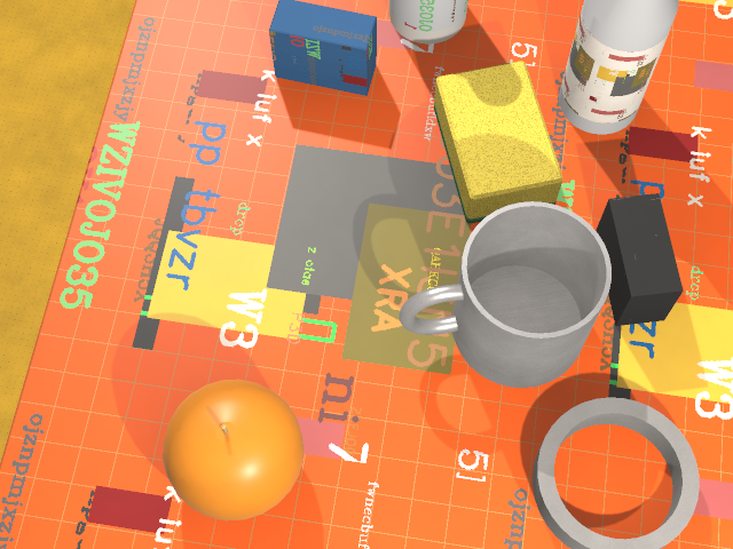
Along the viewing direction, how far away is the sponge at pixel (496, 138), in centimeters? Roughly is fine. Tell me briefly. 75 centimeters from the camera.
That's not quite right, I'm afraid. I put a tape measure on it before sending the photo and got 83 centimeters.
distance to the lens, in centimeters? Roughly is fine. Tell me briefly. That's 83 centimeters.
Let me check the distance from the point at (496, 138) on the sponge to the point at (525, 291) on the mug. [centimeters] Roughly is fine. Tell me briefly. I get 11 centimeters.
